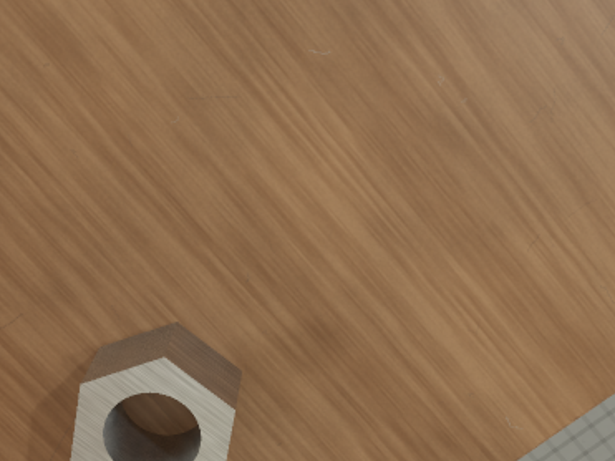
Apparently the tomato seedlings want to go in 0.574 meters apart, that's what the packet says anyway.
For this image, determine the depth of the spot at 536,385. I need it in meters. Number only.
0.247
